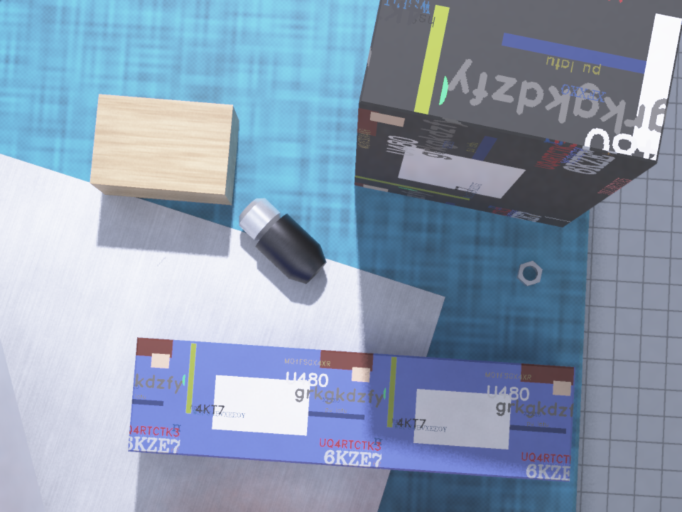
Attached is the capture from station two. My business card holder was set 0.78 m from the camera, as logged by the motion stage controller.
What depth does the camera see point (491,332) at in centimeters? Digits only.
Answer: 57.7
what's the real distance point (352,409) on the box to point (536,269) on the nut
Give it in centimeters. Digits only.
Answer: 10.5
